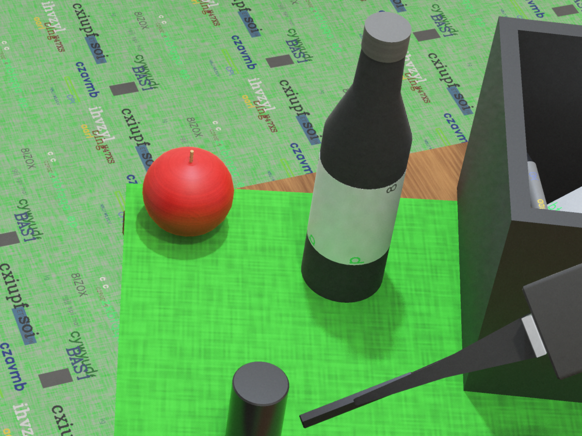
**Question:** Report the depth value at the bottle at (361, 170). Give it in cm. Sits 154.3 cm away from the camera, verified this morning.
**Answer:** 154.3 cm

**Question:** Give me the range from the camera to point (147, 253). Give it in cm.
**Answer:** approx. 168.4 cm

